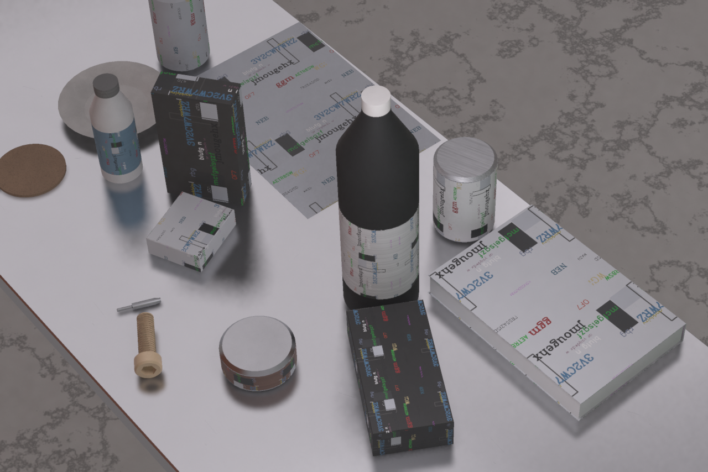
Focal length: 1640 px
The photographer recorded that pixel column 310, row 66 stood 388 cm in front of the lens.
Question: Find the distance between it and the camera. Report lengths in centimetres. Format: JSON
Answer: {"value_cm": 388}

